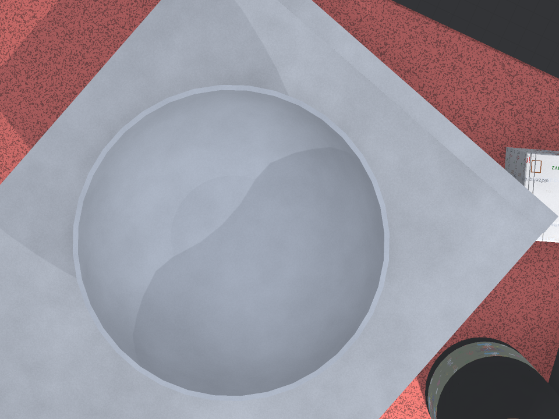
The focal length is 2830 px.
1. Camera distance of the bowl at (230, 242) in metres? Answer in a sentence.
The bowl at (230, 242) sits about 1.71 m away.
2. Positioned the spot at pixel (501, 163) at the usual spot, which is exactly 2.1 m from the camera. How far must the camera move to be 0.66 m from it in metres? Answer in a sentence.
Going by the figure you gave, it's 1.44 m.
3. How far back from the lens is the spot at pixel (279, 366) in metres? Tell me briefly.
1.59 m.
